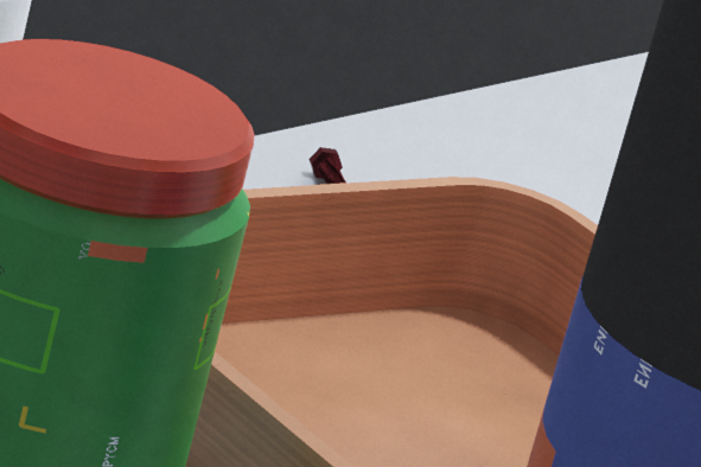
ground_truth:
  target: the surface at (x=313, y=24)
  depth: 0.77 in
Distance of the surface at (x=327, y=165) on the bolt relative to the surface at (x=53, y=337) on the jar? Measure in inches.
Roughly 14.7 in.
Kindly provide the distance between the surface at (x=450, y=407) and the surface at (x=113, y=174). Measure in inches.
Roughly 10.3 in.
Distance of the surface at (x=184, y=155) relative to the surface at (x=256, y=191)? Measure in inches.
Roughly 9.3 in.
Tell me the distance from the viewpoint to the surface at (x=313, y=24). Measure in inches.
I think there's been a mix-up: it looks like 138.8 in, not 0.77 in.
